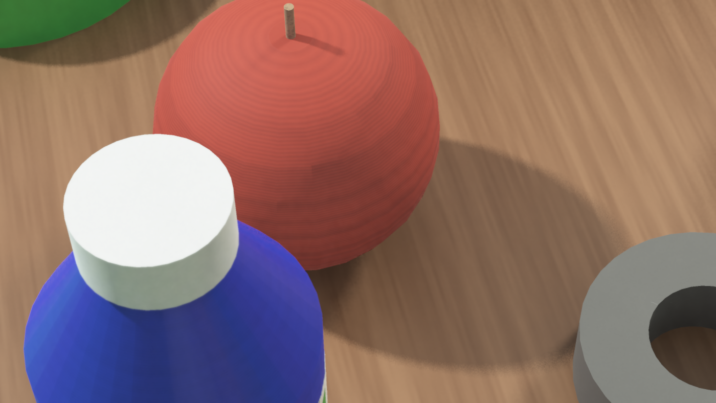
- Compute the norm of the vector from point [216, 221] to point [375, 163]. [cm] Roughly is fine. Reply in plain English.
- Straight-line distance, point [216, 221] to point [375, 163]: 12 cm.
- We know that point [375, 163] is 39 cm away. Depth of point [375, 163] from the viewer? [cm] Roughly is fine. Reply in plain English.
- The depth at point [375, 163] is 39 cm.
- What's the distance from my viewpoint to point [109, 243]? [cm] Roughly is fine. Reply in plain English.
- Point [109, 243] sits 27 cm from the camera.
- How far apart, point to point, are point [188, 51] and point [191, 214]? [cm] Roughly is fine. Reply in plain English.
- As the crow flies, point [188, 51] to point [191, 214] is 14 cm.
